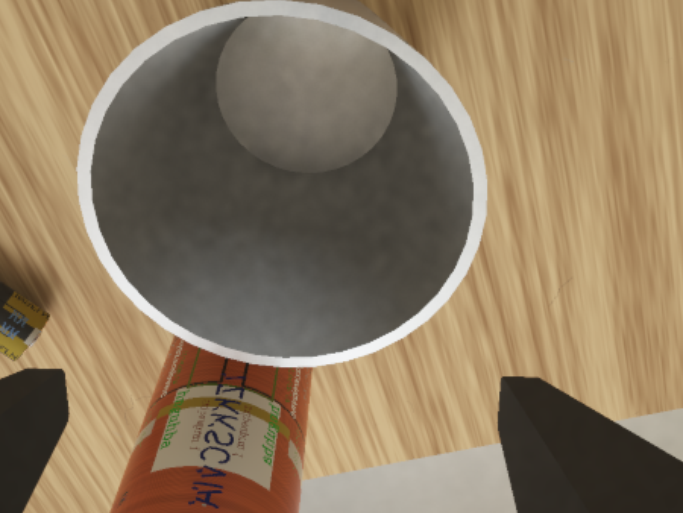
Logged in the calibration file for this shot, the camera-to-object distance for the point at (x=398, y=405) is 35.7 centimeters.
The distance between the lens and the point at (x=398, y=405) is 35.7 centimeters.
